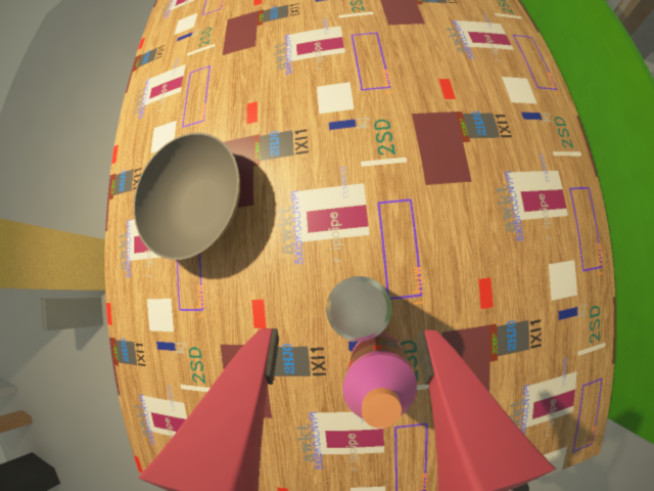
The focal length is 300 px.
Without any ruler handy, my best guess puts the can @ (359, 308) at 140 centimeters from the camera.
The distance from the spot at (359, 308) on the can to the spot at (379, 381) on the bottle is 6.3 centimeters.
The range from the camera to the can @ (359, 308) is 23.5 centimeters.
